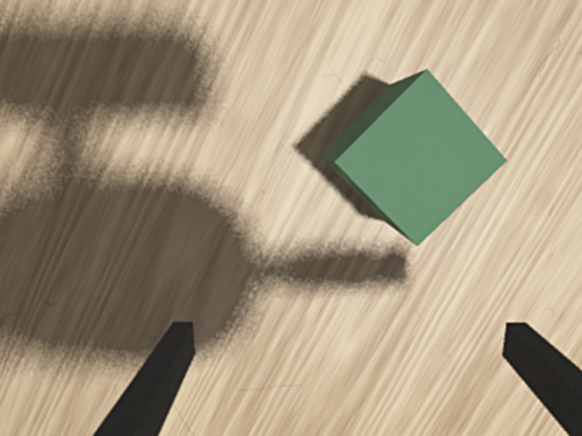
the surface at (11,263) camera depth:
6.9in
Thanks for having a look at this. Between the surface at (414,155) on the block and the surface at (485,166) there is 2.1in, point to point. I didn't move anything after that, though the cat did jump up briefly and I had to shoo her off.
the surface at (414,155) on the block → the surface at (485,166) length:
2.1in
